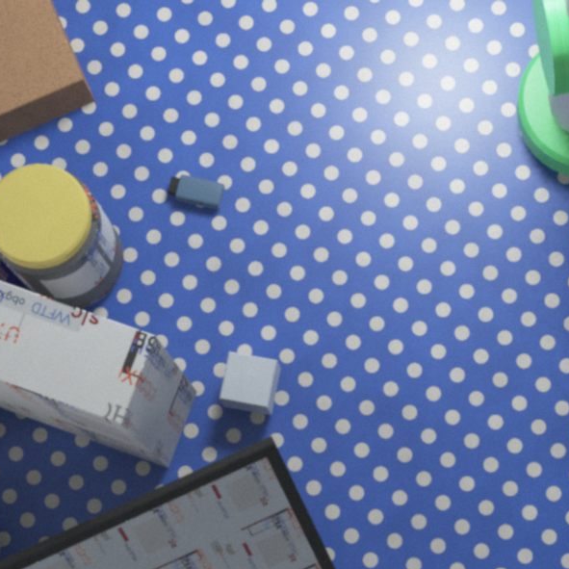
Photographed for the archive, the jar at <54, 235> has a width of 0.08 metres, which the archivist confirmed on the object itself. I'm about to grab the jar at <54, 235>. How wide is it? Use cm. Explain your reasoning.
Physical size ≈ 8.0 cm (from the question)
There's nothing to calculate: the width is 8.0 cm.
